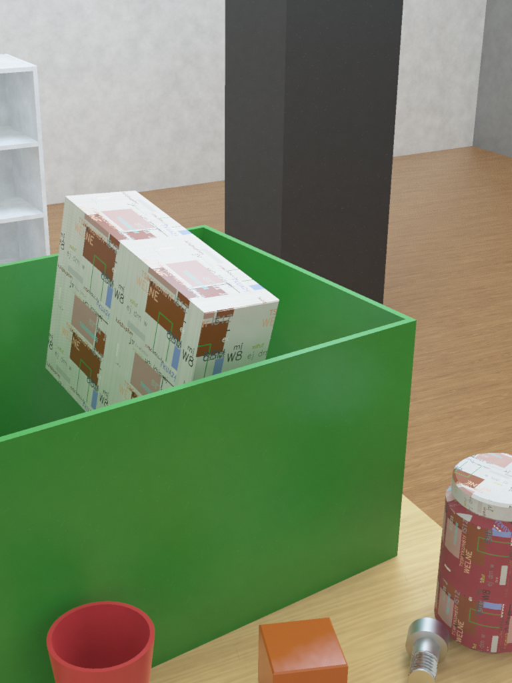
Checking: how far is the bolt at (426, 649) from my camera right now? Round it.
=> I'd estimate 0.74 m.
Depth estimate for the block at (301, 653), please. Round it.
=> The block at (301, 653) sits about 0.7 m away.
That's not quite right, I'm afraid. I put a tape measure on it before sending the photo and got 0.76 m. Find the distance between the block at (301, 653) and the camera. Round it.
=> It's 0.76 m, as stated.
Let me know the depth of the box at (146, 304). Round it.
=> Depth: 0.84 m.
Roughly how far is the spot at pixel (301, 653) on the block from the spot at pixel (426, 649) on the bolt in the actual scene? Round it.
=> 0.11 m
